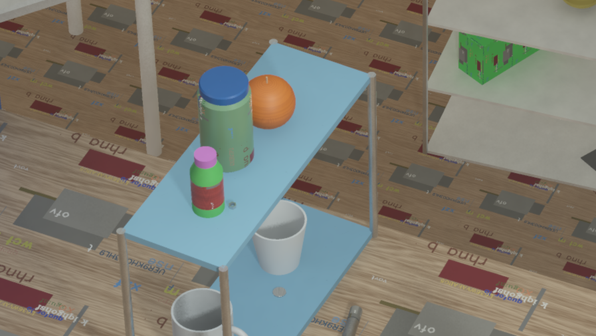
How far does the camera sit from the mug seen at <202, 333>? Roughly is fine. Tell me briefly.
Roughly 4.5 meters from the viewpoint.
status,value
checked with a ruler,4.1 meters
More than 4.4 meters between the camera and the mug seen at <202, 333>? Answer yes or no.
no
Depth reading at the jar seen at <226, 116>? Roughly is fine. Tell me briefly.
4 meters.
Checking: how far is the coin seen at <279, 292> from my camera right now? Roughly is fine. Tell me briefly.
The camera is 4.3 meters from the coin seen at <279, 292>.
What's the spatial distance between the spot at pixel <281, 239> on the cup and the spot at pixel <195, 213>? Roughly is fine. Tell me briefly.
I get 0.3 meters.
